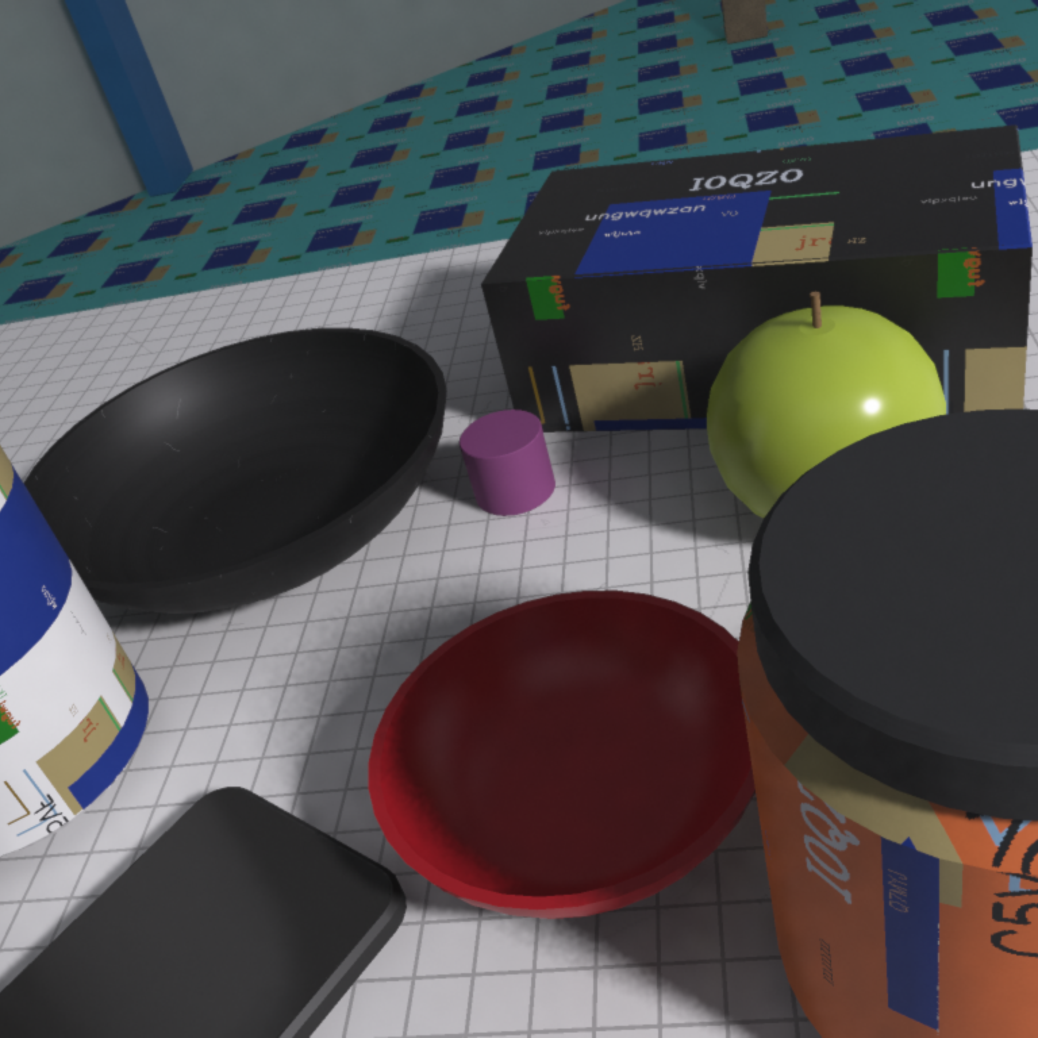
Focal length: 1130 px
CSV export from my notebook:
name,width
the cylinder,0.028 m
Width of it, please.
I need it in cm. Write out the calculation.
True size: about 2.8 cm (given)
No estimate is needed, so the answer is 2.8 cm.
